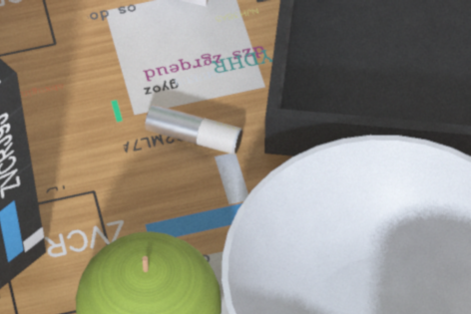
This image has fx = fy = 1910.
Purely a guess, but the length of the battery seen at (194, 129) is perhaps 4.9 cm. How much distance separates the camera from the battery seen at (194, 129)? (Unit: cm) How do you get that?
Physical span ≈ 5.2 cm
Edges: (146, 116), (241, 142)
Span in the image = √((241 − 146)² + (142 − 116)²) = 98 px
Depth = focal length × physical span ÷ span in the image = 1910 × 5.2 ÷ 98 = 101.3 cm
